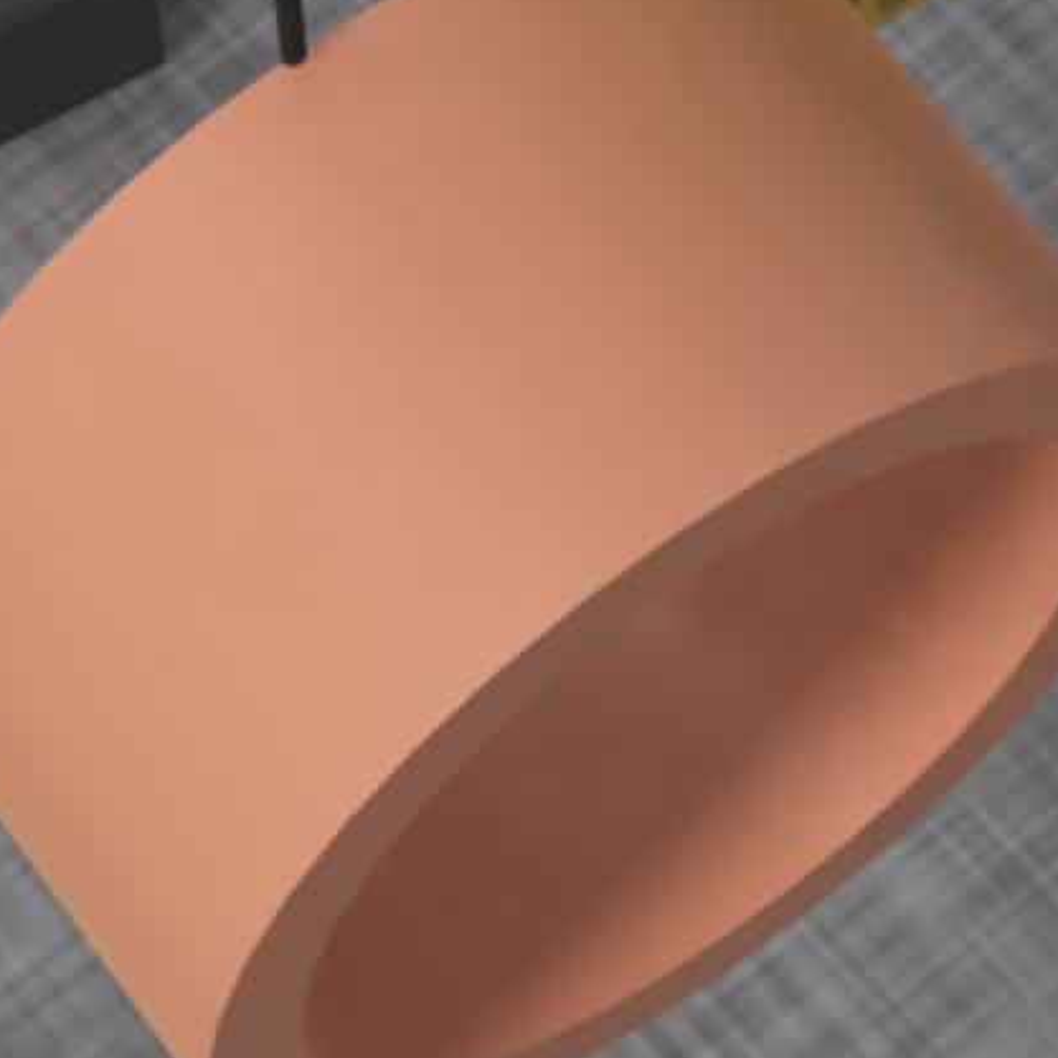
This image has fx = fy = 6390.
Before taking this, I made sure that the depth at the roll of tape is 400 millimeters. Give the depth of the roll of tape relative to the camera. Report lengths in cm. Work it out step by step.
Depth ≈ 40.0 cm (as stated)
There's nothing to calculate: the depth is 40.0 cm.
